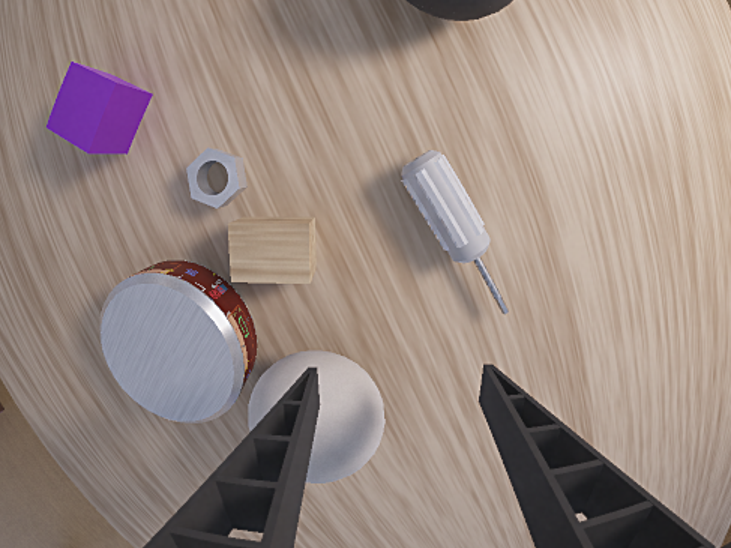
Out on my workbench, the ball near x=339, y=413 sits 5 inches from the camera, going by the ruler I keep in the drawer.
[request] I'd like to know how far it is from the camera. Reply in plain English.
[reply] 5 inches from the camera.
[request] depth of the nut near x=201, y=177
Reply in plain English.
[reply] 6 inches from the camera.
